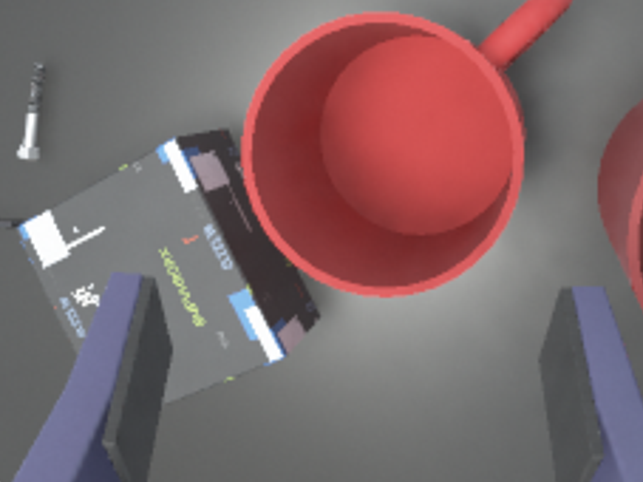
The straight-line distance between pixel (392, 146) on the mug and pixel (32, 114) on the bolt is 16.9 cm.
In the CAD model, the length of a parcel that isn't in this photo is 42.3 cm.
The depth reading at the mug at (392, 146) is 32.4 cm.
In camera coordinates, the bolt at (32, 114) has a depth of 36 cm.
